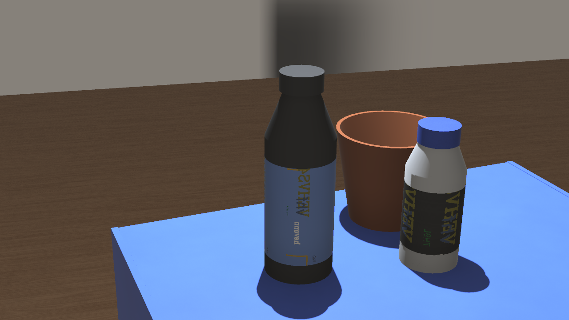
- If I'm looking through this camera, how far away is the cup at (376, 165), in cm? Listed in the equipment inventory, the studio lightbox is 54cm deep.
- 60.4 centimeters
